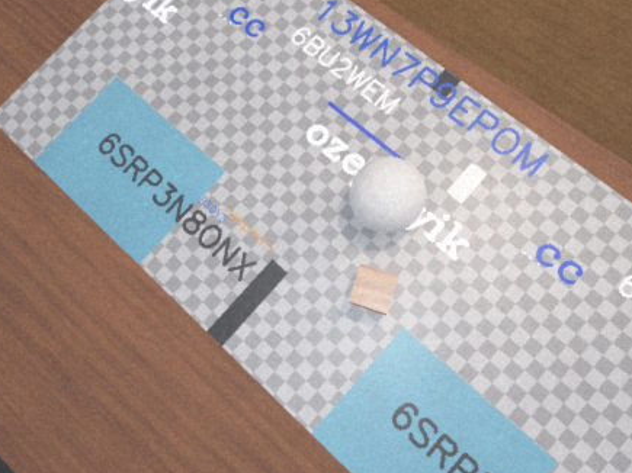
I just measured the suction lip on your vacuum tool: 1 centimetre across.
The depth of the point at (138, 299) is 39 centimetres.
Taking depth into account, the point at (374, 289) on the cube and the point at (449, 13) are 70 centimetres apart.
